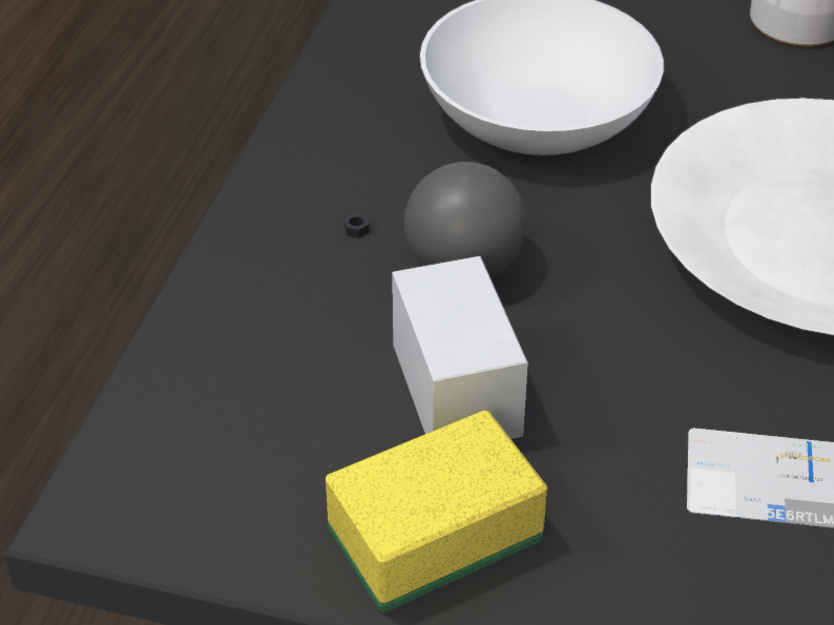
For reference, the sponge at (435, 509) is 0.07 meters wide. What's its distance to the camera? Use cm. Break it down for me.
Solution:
Physical span = 7.0 cm (as stated)
Endpoints: (407, 442), (467, 573)
Span in pixels = √((467 − 407)² + (573 − 442)²) = 144 px
Focal length ≈ 1590 px
Depth = focal length × physical span ÷ span in pixels = 1590 × 7.0 ÷ 144 = 77.3 cm
